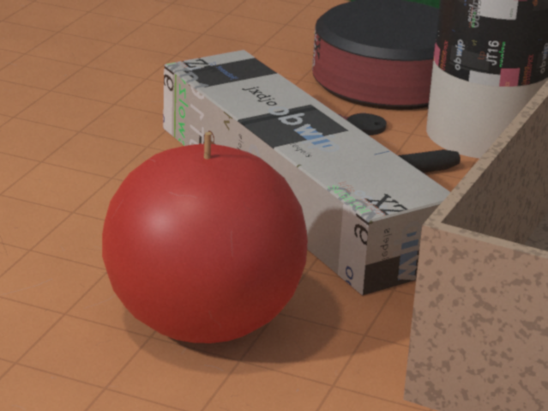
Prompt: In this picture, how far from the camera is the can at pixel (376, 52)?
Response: 75.4 centimeters

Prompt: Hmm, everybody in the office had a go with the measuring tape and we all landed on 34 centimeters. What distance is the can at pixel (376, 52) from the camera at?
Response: 34 centimeters

